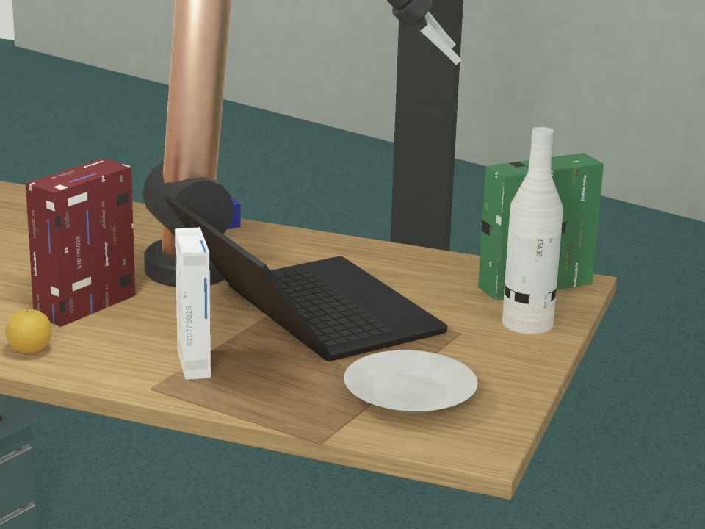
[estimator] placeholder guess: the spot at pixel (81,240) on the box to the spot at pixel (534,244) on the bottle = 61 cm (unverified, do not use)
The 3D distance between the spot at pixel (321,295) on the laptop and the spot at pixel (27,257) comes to 51 cm.
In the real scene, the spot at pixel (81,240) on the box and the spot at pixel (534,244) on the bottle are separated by 66 cm, point to point.
